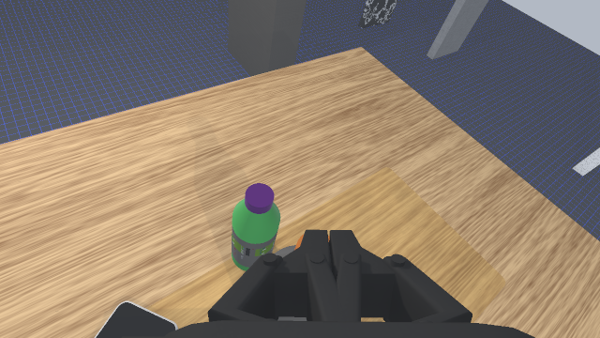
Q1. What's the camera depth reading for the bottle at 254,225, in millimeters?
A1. 343

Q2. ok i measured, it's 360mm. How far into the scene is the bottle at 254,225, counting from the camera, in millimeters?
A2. 360

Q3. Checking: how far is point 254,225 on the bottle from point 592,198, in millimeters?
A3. 2622

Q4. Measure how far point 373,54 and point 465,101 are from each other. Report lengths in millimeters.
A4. 832

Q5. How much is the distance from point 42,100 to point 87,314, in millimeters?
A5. 1927

